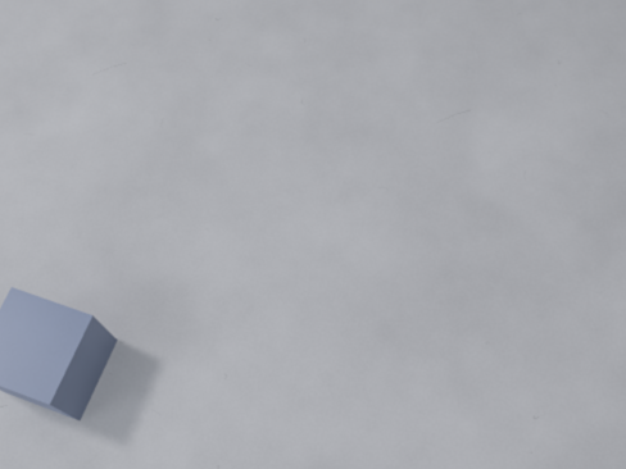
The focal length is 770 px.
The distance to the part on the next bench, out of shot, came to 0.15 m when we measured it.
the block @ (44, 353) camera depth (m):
0.277
